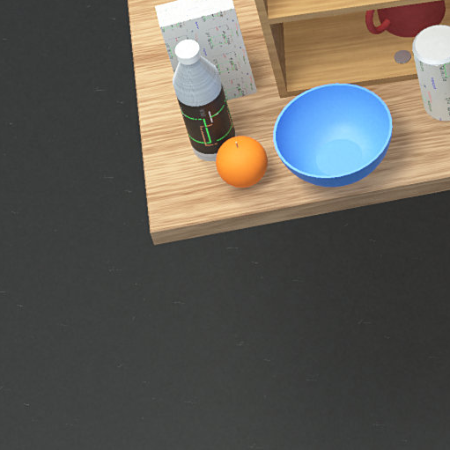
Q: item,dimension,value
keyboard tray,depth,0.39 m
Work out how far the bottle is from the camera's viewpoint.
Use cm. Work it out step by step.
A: Actual size ~ 5.8 cm
Edge pixels: (180, 106), (224, 93)
Size in the image = sqrt((224 - 180)**2 + (106 - 93)**2) = 46 px
Focal length ~ 2970 px
Distance from the camera = focal length * actual size / size in the image = 2970 * 5.8 / 46 = 374.5 cm
